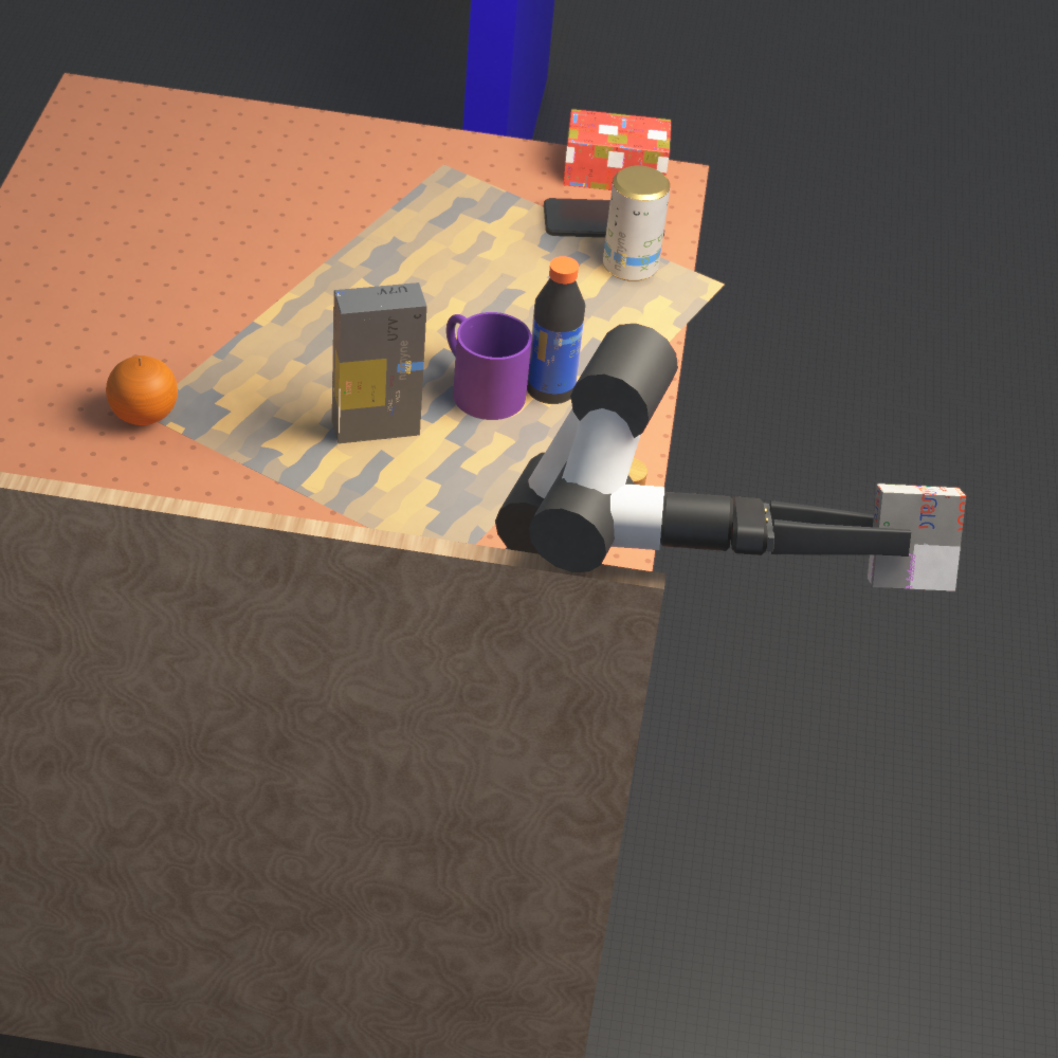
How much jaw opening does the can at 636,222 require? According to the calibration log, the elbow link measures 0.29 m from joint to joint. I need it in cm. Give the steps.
Distance from the camera ~ 246.8 cm
Endpoints: (608, 219), (663, 227)
Apparent size = sqrt((663 - 608)**2 + (227 - 219)**2) = 56 px
Focal length ~ 2150 px
True size = distance from the camera * apparent size / focal length = 246.8 * 56 / 2150 = 6.4 cm
